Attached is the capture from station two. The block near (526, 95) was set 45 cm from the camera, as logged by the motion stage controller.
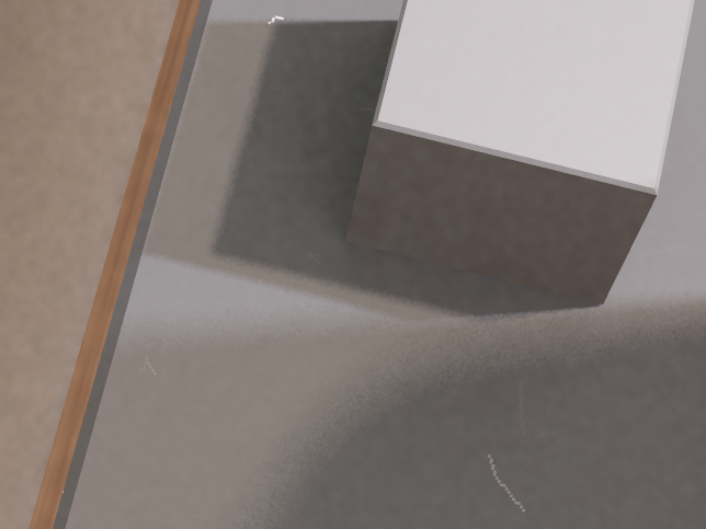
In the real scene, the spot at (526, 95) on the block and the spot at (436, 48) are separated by 1.9 cm, point to point.
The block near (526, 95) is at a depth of 45 cm.
